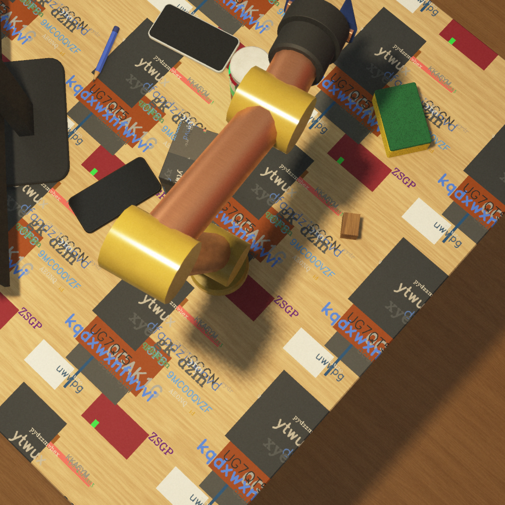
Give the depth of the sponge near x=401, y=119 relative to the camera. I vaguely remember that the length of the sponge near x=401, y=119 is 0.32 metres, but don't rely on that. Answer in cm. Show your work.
Physical span ≈ 11.1 cm
Edge pixels: (392, 87), (410, 152)
Span in pixels = √((410 - 392)² + (152 - 87)²) = 67 px
Focal length ≈ 830 px
Distance = focal length · physical span / span in pixels = 830 · 11.1 / 67 = 137.5 cm
